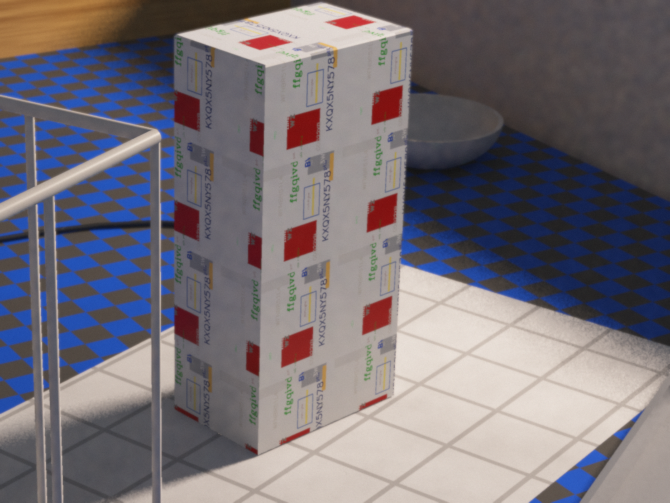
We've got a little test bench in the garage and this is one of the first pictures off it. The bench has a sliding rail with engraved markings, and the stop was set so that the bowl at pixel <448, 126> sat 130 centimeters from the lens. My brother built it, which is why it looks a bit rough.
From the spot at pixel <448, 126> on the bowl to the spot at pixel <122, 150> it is 74.9 centimeters.
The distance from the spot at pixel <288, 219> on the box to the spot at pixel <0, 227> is 34.7 centimeters.
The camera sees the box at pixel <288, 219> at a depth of 83.5 centimeters.
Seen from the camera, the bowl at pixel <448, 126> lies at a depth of 130 centimeters.
